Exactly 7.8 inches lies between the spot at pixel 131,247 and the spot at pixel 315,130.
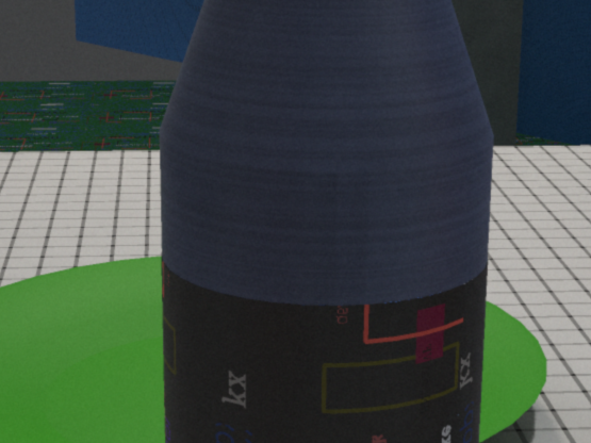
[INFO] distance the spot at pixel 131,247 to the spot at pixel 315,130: 7.8 inches
